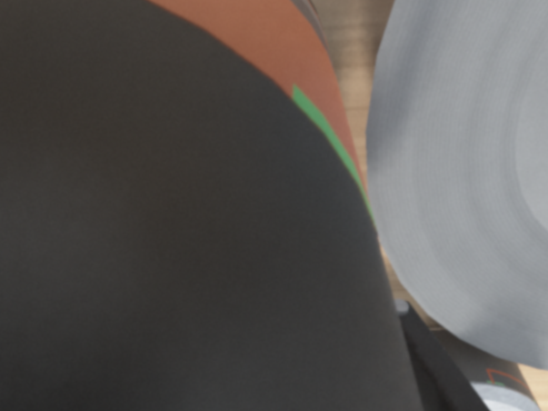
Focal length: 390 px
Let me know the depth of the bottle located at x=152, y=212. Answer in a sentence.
The range from the camera to the bottle located at x=152, y=212 is 1.1 cm.

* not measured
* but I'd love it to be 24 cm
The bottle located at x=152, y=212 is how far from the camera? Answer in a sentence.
The range from the camera to the bottle located at x=152, y=212 is 1.1 cm.

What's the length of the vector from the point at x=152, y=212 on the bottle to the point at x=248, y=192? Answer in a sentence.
The segment joining the point at x=152, y=212 on the bottle and the point at x=248, y=192 has a length of 0.4 cm.

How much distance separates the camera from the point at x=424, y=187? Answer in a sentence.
The point at x=424, y=187 is at a depth of 12.4 cm.

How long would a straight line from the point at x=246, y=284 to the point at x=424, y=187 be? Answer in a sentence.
In the real scene, the point at x=246, y=284 and the point at x=424, y=187 are separated by 12.3 cm, point to point.

